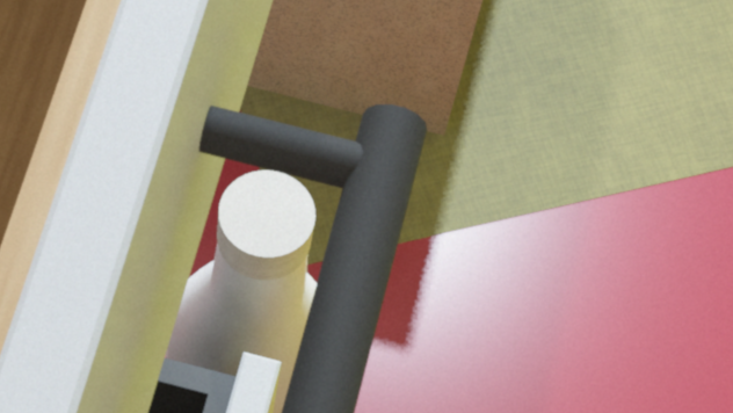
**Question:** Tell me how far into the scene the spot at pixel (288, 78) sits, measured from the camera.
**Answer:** Roughly 0.907 meters.

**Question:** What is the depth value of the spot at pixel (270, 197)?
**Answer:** Roughly 0.637 meters.

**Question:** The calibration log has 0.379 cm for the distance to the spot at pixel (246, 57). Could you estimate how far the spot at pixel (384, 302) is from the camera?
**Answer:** Roughly 0.88 meters.

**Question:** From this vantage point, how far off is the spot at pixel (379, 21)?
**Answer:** Roughly 0.85 meters.

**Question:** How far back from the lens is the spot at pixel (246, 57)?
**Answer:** Roughly 0.379 meters. The 0.379 cm figure must have the wrong number or unit.

